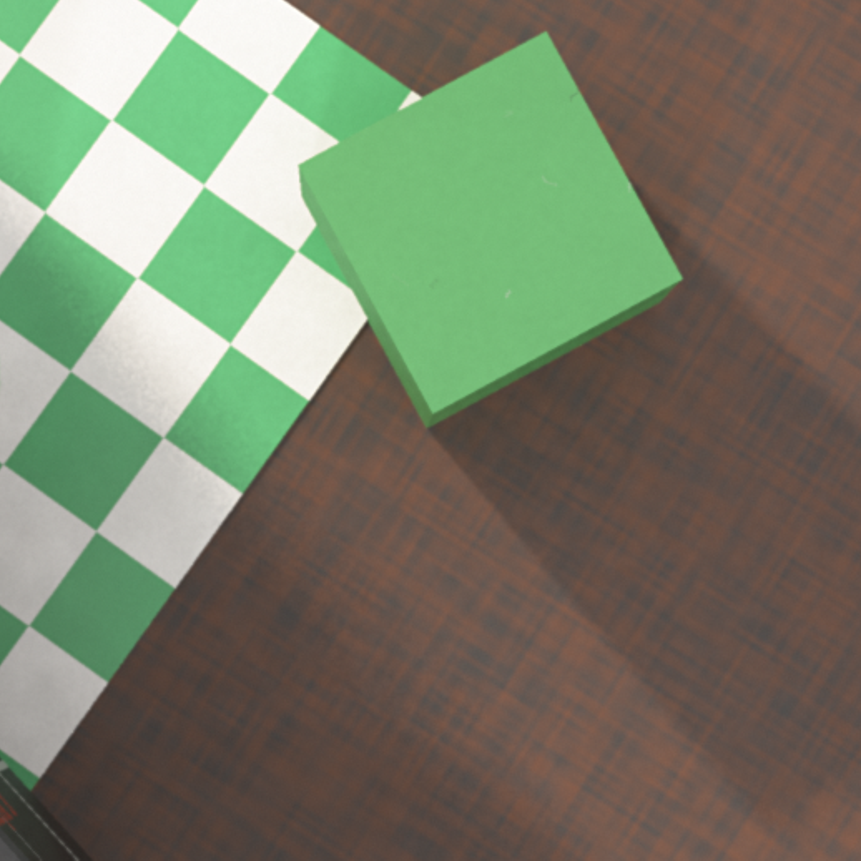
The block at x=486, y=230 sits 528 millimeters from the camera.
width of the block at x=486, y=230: 42 millimeters.
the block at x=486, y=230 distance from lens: 528 millimeters.
